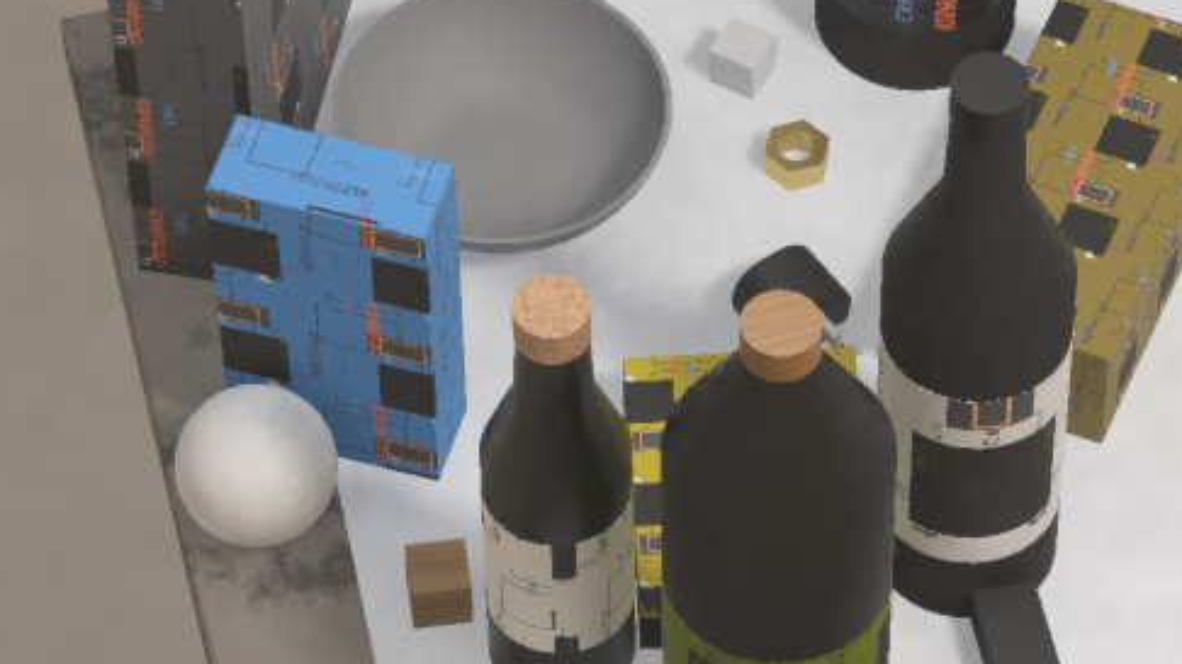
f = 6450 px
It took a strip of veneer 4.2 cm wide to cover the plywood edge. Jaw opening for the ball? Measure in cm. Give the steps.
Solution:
Depth ≈ 261.5 cm
Edge pixels: (176, 465), (336, 465)
Span in pixels = 336 − 176 = 160 px
Real span = depth × span in pixels / focal length = 261.5 × 160 / 6450 = 6.5 cm
